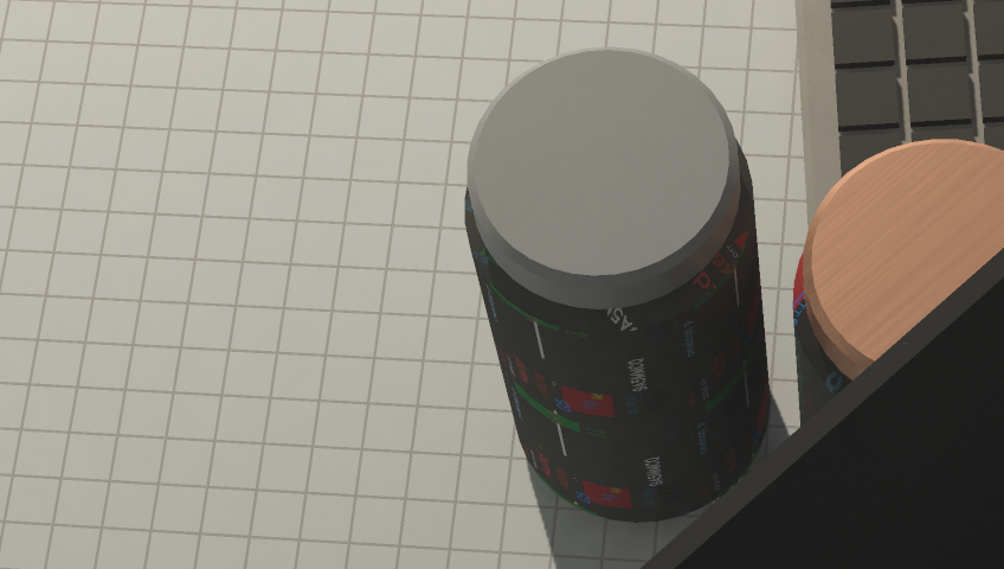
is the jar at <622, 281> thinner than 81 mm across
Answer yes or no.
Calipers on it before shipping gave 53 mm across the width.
yes
